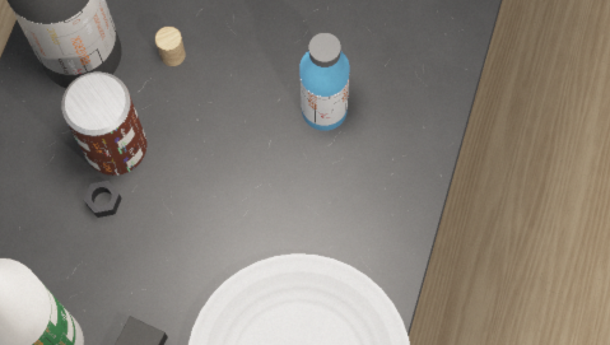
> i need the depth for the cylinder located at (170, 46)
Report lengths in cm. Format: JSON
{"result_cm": 122.8}
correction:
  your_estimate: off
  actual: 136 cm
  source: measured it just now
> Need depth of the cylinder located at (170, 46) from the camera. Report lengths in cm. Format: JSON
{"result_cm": 136}
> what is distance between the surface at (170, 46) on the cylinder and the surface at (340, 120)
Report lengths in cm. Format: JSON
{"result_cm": 21.5}
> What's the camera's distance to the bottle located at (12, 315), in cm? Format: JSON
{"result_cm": 106.4}
